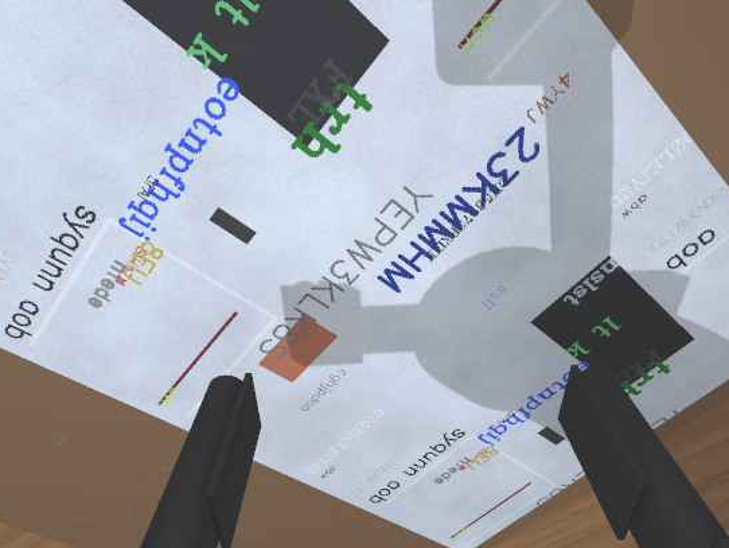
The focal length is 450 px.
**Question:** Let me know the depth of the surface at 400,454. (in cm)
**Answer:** The camera is 21.2 cm from the surface at 400,454.

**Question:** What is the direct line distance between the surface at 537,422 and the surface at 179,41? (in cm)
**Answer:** It's about 20.2 cm.

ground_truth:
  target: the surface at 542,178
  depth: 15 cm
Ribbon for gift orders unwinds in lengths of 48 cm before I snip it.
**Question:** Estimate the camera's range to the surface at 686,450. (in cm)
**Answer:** 23.2 cm.

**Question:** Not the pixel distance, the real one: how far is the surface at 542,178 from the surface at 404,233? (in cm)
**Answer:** 5 cm

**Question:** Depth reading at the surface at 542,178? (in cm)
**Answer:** 15 cm from the camera.

